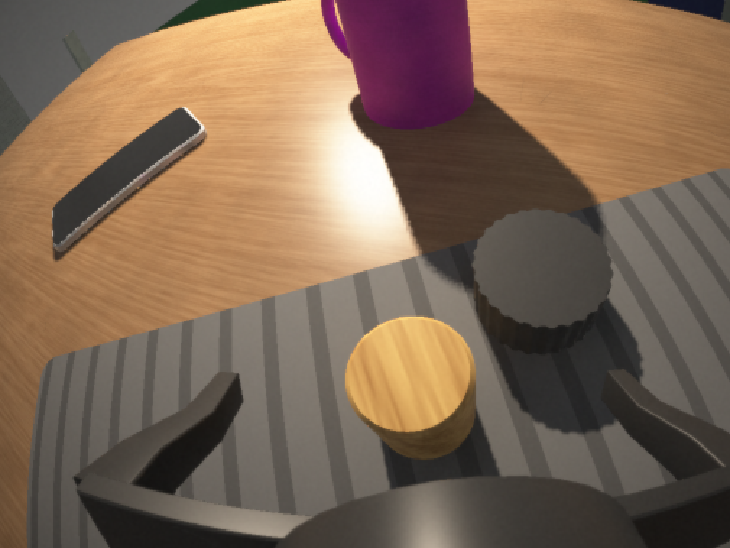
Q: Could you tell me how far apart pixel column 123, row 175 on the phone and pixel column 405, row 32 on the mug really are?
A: 245 mm
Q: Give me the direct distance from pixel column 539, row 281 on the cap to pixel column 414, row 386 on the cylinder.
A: 65 mm
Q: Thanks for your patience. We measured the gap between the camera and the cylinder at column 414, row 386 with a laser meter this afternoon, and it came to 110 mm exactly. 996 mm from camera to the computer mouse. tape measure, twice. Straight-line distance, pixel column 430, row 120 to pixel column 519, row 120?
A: 56 mm
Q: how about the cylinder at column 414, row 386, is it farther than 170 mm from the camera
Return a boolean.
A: False
